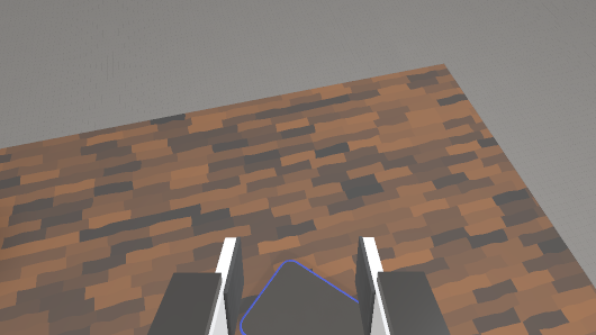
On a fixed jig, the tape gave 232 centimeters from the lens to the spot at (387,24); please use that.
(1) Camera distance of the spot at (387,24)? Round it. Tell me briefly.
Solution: 232 centimeters from the camera.
